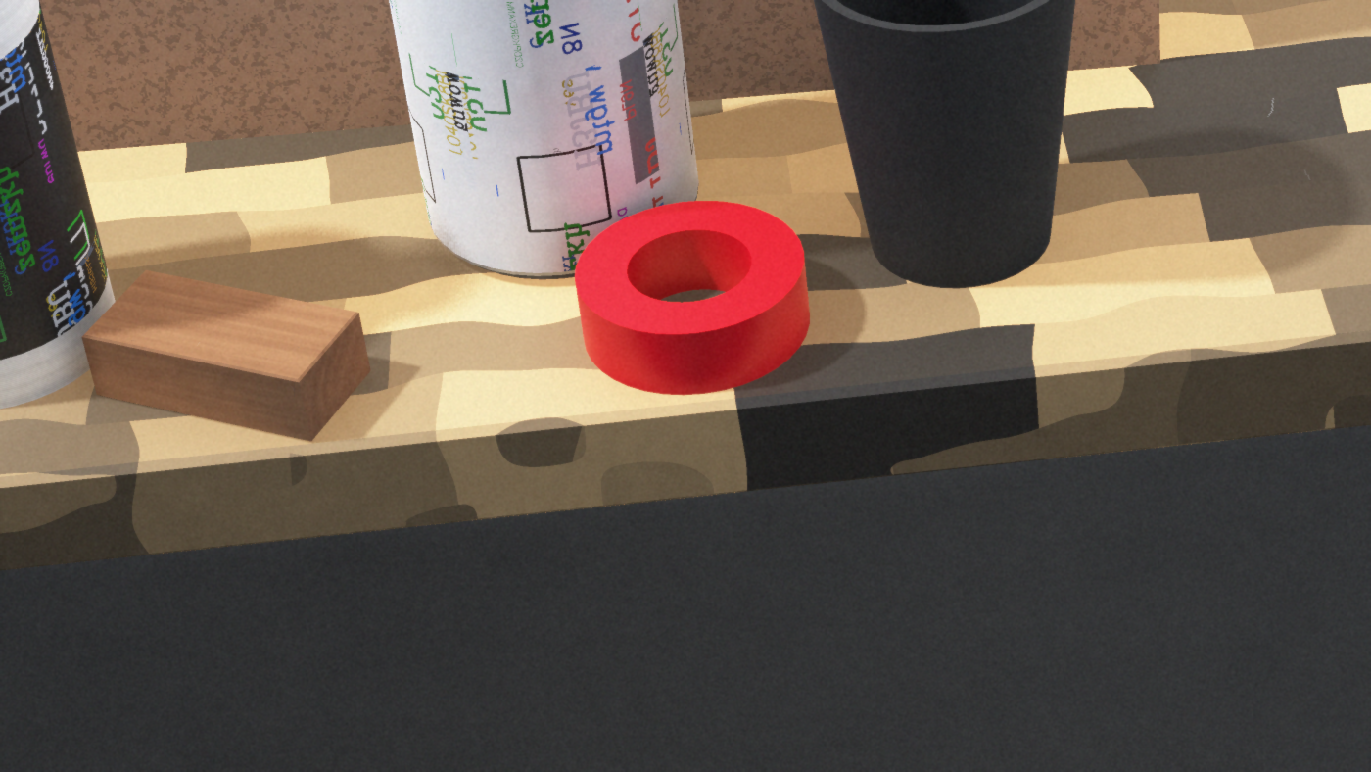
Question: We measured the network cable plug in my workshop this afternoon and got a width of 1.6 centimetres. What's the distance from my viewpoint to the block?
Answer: 83.2 centimetres

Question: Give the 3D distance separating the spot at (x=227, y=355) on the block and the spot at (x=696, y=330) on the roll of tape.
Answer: 11.8 centimetres

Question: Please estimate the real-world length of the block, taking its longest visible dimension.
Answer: 7 centimetres

